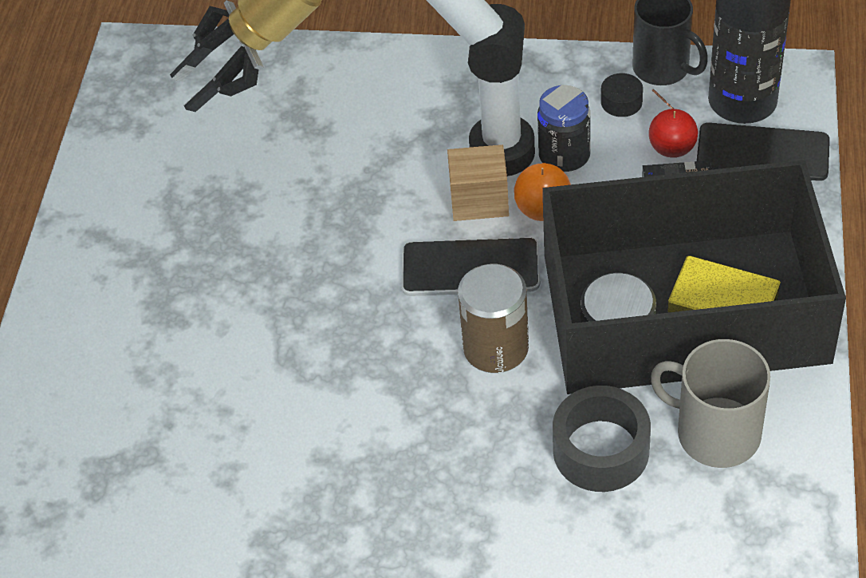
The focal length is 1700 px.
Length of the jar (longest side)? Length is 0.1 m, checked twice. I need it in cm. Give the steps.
Real span = 10.0 cm (your figure)
Answer: 10.0 cm
